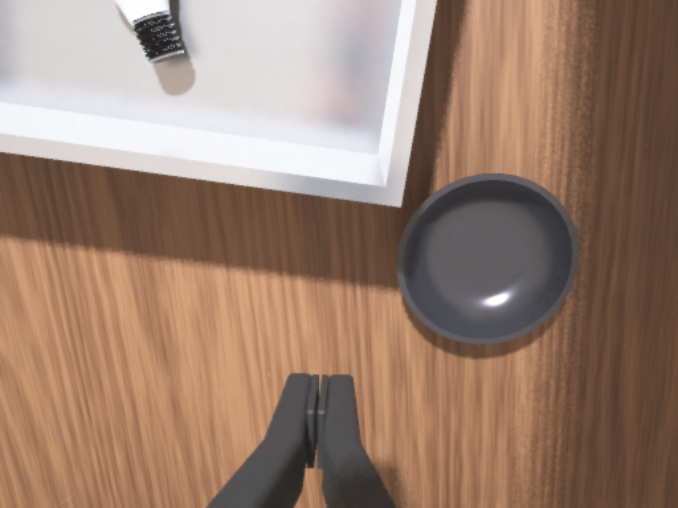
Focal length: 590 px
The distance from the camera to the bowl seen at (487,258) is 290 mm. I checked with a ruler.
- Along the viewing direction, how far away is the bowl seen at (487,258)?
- 290 mm
